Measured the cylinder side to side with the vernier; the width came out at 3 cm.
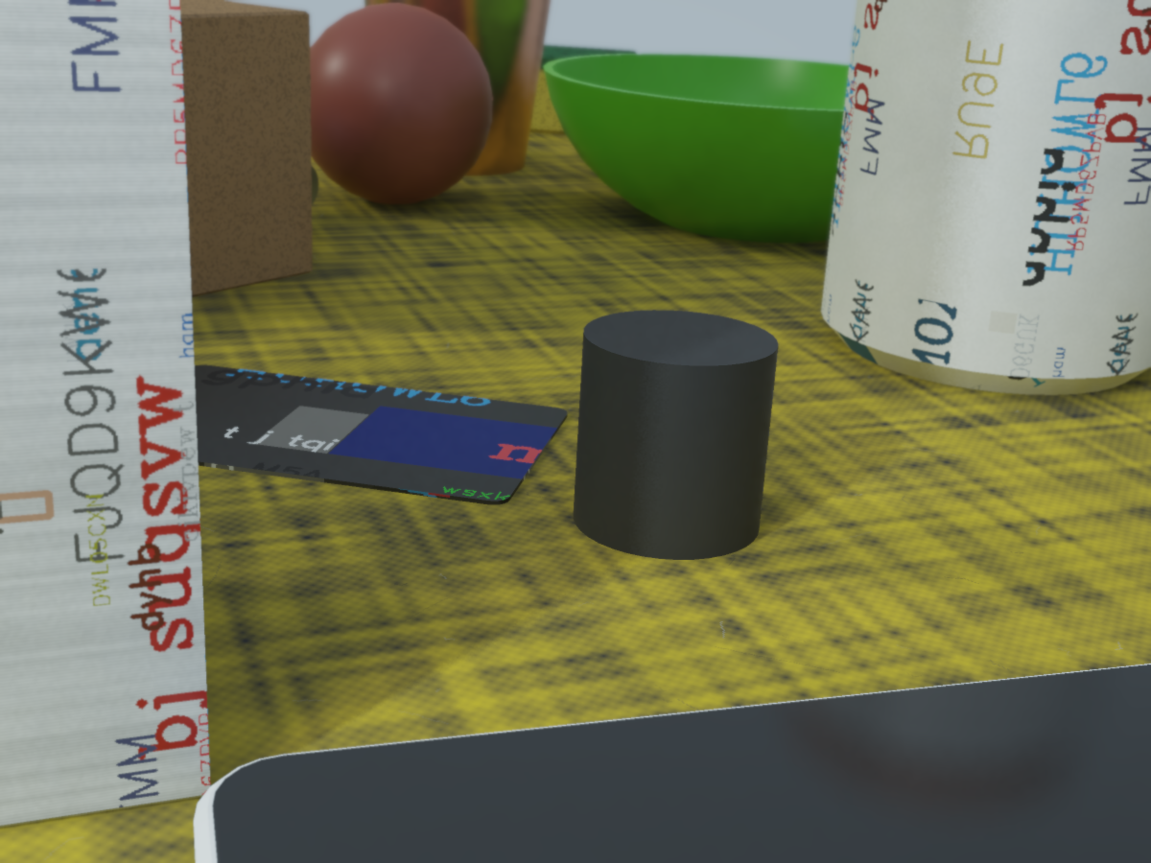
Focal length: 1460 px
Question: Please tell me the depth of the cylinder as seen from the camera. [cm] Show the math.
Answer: Real span: about 3.0 cm (as stated)
Edge pixels: (578, 427), (767, 442)
Span in the image = sqrt((767 - 578)^2 + (442 - 427)^2) = 190 px
Distance from the camera = focal length * real span / span in the image = 1460 * 3.0 / 190 = 23.1 cm
